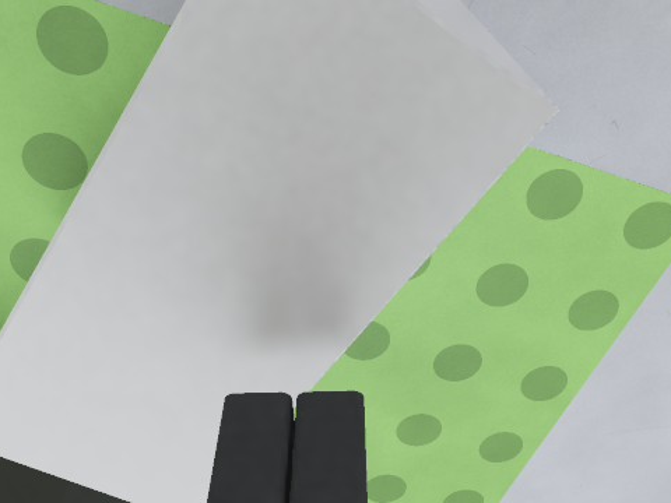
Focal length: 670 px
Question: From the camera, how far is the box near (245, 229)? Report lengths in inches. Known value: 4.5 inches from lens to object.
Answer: 4.5 inches

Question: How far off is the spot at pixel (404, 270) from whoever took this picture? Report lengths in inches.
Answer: 4.7 inches

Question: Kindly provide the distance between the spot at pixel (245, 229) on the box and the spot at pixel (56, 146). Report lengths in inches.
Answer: 4.1 inches

